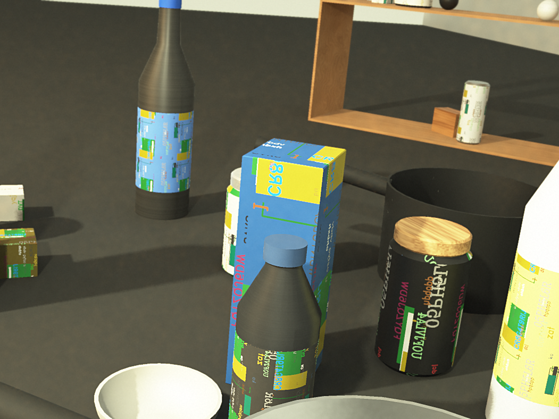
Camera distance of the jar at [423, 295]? 67.2 centimetres
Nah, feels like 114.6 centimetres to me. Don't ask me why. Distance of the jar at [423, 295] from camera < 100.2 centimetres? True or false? True
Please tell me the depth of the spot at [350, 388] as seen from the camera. 67.3 centimetres
